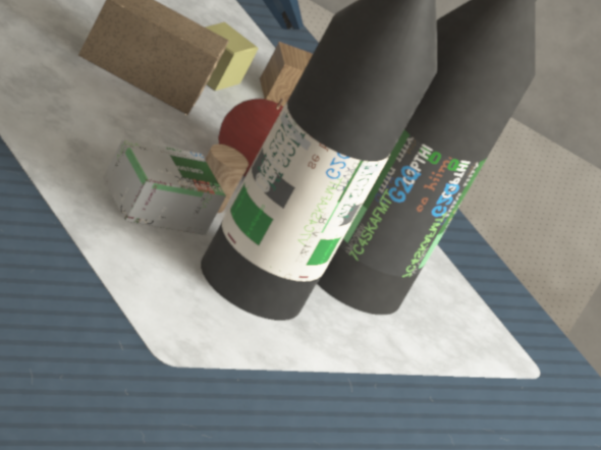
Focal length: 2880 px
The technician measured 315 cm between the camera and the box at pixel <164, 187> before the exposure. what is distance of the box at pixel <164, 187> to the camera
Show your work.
Distance from the camera = 315.0 cm (from the question)
There's nothing to calculate: the depth is 315.0 cm.
